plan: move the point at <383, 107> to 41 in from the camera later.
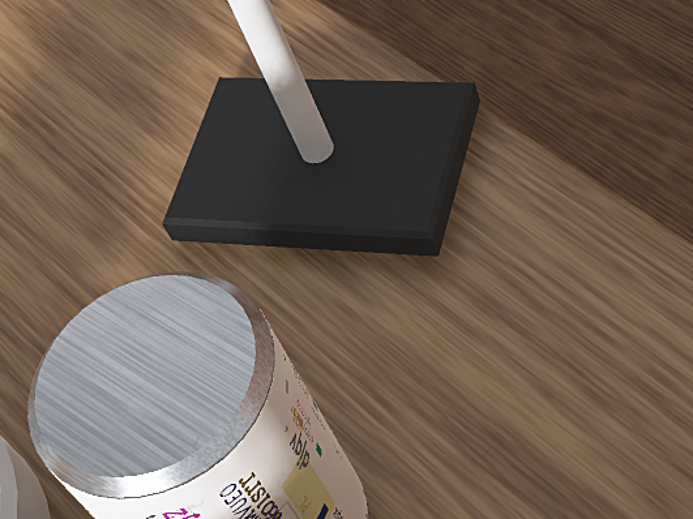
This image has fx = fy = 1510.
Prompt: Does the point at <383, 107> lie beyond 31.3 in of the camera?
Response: no

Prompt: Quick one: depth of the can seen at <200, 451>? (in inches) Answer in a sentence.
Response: Seen from the camera, the can seen at <200, 451> lies at a depth of 16 in.

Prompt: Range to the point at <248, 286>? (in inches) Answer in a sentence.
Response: In camera coordinates, the point at <248, 286> has a depth of 22.8 in.

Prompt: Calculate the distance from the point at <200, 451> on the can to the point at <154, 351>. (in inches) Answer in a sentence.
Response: The straight-line distance between the point at <200, 451> on the can and the point at <154, 351> is 1.5 in.

